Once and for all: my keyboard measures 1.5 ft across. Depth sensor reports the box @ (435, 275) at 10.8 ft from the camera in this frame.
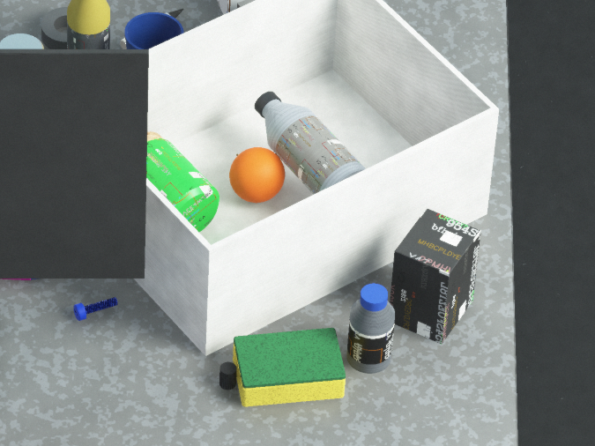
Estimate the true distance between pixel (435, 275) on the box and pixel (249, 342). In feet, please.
0.6 ft

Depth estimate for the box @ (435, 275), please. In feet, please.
10.8 ft

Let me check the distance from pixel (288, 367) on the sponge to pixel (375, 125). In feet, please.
1.2 ft

